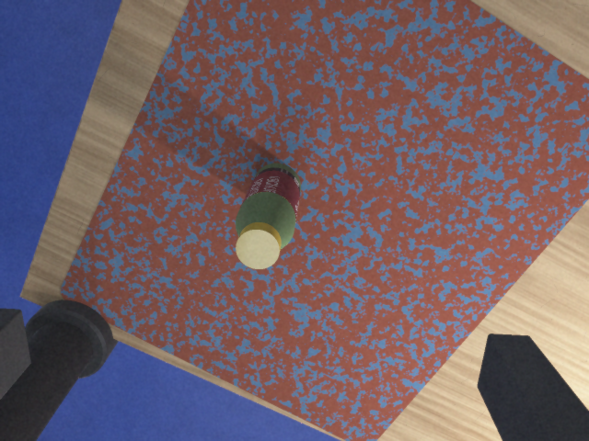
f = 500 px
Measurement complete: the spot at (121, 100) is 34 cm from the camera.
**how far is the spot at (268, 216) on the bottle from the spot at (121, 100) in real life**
14.8 cm

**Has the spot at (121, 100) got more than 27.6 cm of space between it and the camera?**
yep

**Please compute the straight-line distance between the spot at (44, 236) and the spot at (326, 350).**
23.8 cm

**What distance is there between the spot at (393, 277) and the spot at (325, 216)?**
7.2 cm

